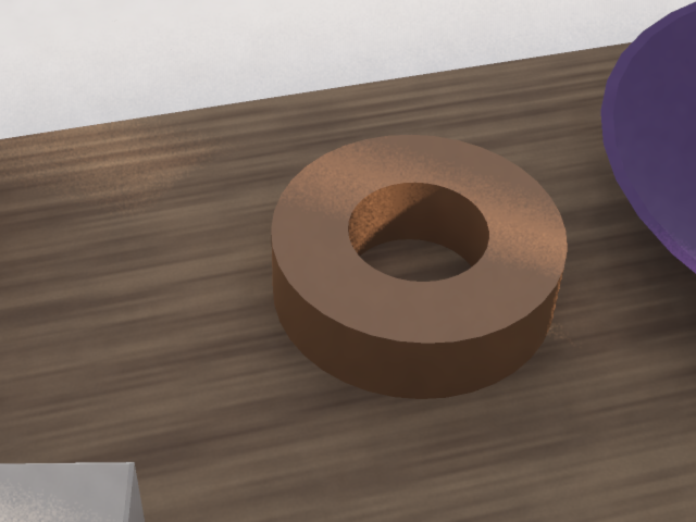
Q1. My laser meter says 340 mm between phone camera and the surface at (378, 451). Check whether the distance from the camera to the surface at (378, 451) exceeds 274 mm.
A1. yes

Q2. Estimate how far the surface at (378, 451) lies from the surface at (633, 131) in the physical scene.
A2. about 144 mm

